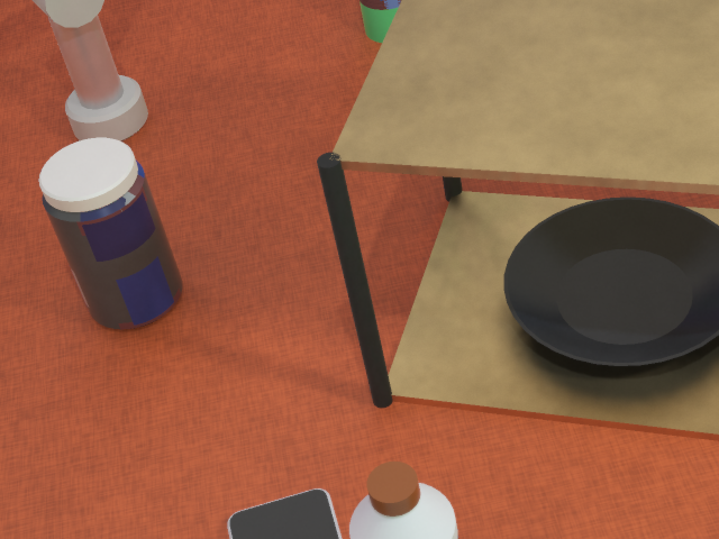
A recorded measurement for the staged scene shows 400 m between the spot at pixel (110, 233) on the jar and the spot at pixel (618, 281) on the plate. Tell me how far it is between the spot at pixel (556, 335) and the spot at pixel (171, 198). It's about 406 mm.
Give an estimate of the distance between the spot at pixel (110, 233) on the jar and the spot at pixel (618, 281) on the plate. That 400 m doesn't fit this picture. I'd estimate 395 mm.
